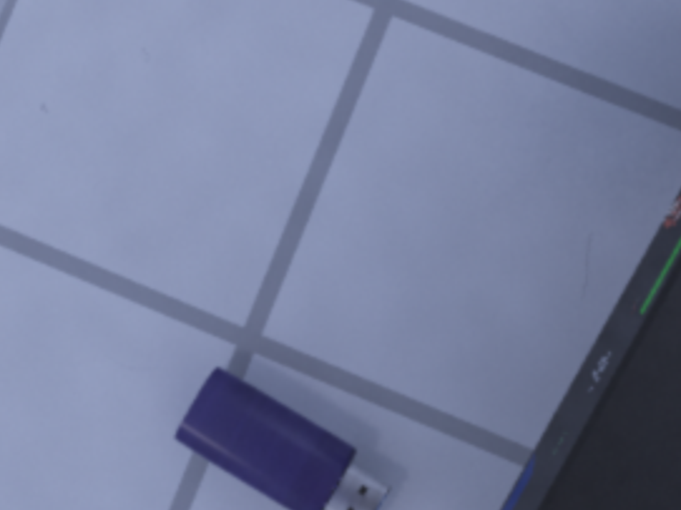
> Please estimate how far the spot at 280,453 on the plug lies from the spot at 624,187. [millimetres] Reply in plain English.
Around 63 millimeters, point to point.
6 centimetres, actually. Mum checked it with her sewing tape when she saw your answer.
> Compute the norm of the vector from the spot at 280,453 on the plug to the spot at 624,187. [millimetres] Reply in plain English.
Straight line: 60 millimeters.
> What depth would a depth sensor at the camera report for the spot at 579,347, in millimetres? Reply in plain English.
The depth is 248 millimeters.
